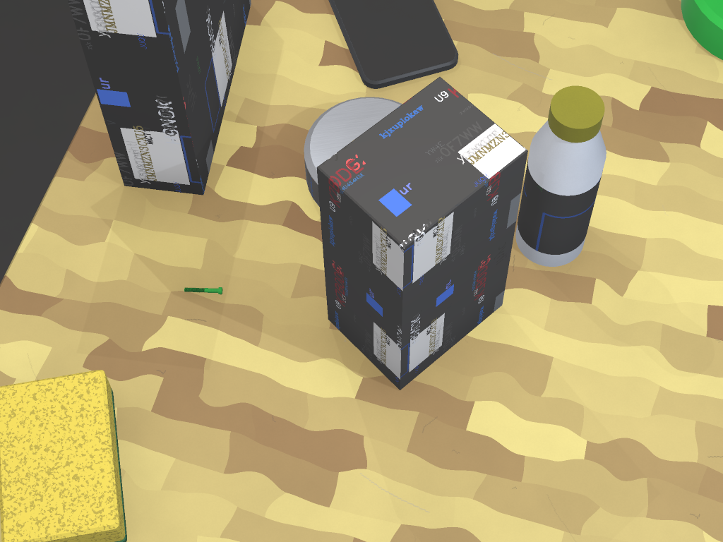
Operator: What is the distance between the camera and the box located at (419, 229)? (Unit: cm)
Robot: 65cm
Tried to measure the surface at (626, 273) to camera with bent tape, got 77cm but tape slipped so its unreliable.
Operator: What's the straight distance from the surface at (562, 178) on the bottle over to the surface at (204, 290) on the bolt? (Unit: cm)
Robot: 24cm
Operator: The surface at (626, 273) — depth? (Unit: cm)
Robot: 83cm
